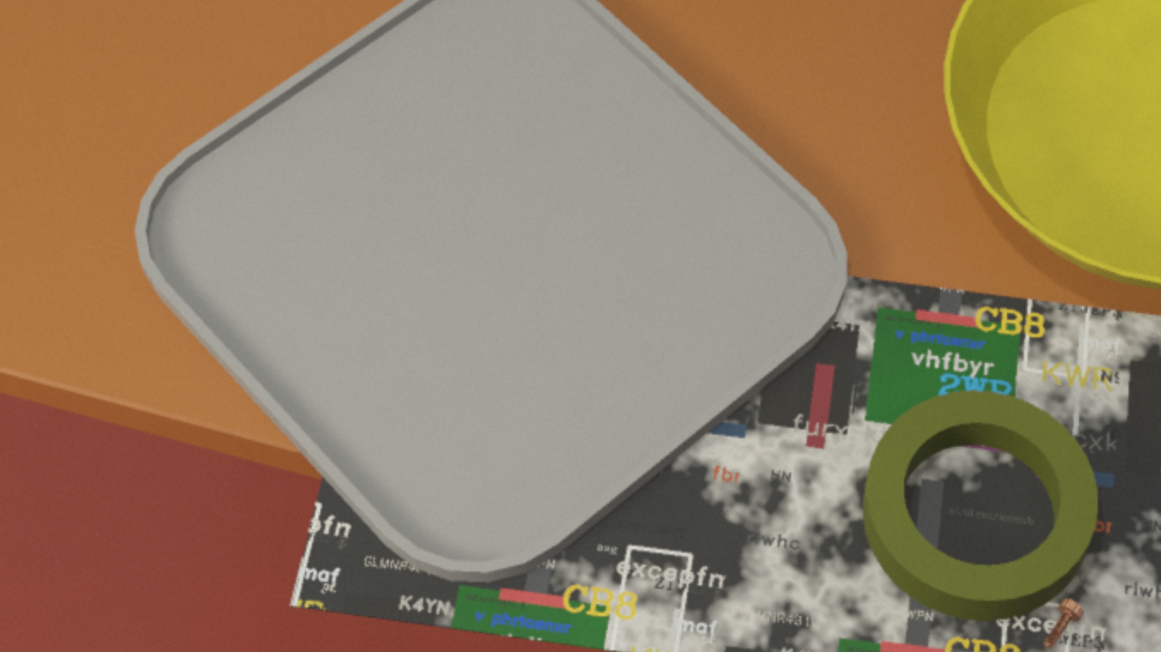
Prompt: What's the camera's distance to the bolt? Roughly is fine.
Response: 121cm.

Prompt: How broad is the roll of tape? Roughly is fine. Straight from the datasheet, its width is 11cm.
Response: 11cm.

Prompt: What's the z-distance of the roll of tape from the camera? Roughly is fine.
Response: 119cm.

